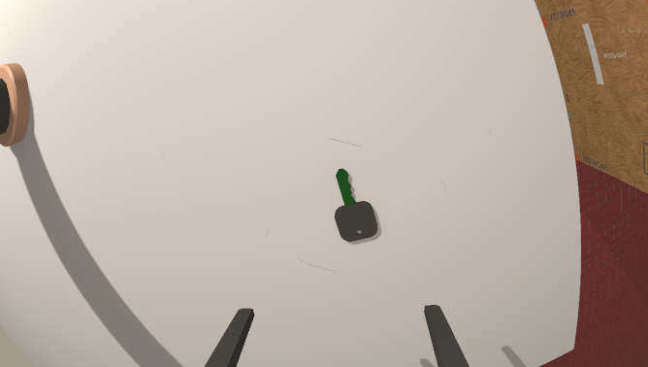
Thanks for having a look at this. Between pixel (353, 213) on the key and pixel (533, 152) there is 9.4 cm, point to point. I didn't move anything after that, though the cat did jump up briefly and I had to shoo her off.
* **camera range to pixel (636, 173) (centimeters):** 26.1
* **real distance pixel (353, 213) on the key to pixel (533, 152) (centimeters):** 9.4
